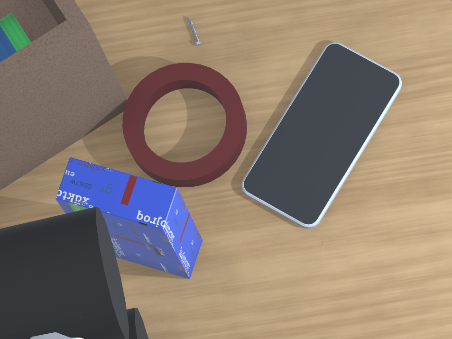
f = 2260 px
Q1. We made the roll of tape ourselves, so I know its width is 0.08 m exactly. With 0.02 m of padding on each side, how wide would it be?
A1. 0.12 m.

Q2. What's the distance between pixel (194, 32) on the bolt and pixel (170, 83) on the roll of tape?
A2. About 0.04 m.

